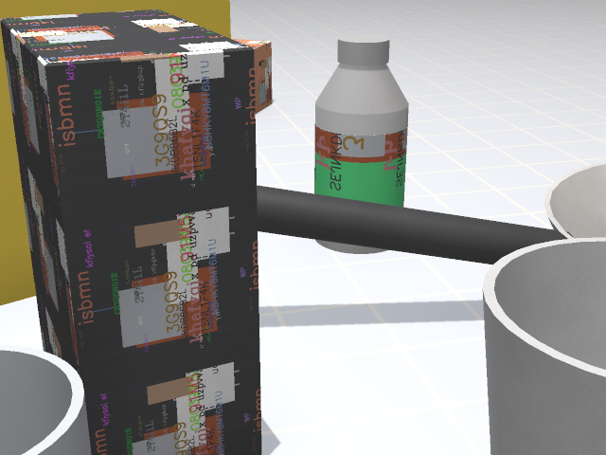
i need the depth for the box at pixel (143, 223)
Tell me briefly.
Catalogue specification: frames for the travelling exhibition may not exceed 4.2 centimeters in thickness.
The camera is separated from the box at pixel (143, 223) by 26.2 centimeters.
